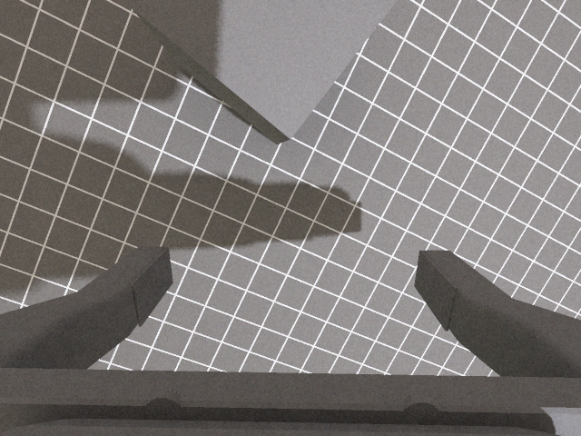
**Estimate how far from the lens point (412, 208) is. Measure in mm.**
148

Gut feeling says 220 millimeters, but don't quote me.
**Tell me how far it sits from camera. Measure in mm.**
148

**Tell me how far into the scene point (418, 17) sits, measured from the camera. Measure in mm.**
131

